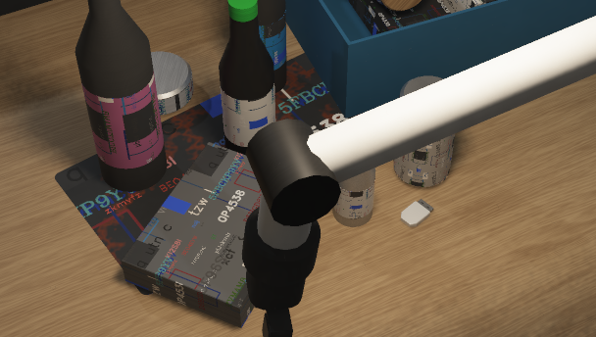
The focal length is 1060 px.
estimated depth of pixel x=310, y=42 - 52.5 inches.
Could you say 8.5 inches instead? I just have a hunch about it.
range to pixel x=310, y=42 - 52.5 inches.
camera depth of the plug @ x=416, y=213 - 46.6 inches.
